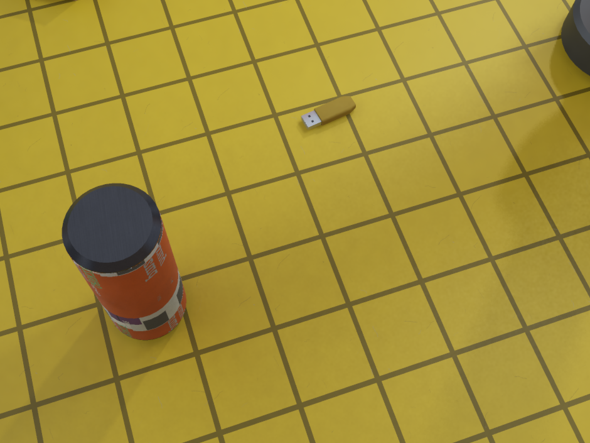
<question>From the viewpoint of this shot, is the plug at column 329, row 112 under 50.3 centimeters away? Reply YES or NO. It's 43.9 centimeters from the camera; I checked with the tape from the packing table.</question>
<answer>YES</answer>
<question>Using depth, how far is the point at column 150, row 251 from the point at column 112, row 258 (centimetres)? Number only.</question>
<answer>1.6</answer>
